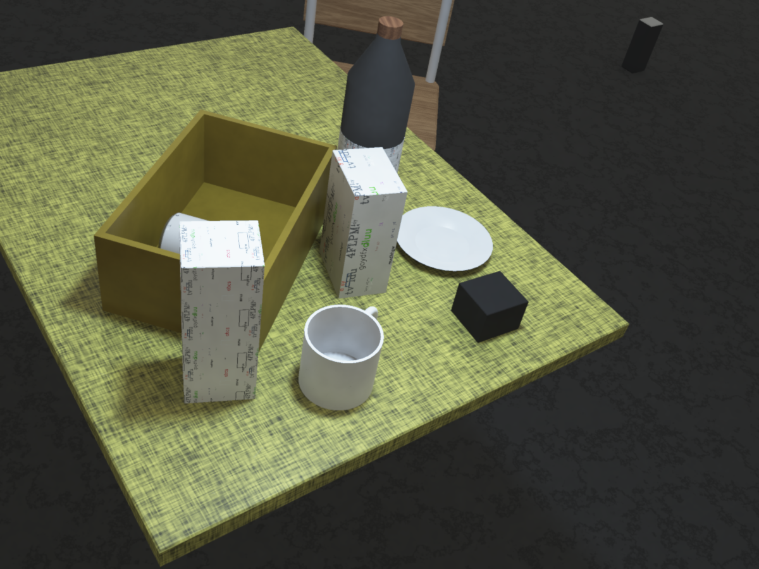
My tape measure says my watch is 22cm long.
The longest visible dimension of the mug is 12cm.
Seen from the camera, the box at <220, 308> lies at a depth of 80cm.
